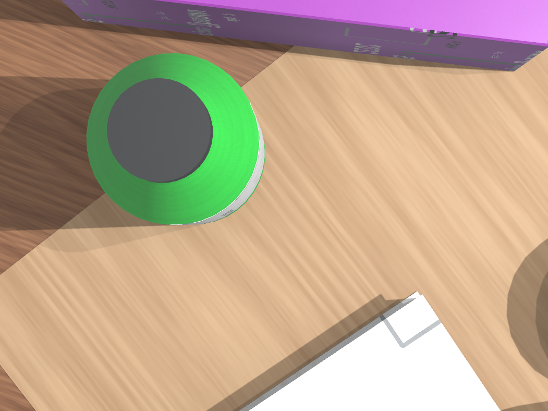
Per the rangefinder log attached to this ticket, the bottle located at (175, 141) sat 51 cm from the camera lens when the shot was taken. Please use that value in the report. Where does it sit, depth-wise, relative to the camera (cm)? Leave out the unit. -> 51
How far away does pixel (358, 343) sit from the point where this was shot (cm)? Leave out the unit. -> 65.5
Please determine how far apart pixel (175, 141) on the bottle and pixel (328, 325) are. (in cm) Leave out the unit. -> 19.6
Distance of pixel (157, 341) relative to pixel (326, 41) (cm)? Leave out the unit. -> 14.6
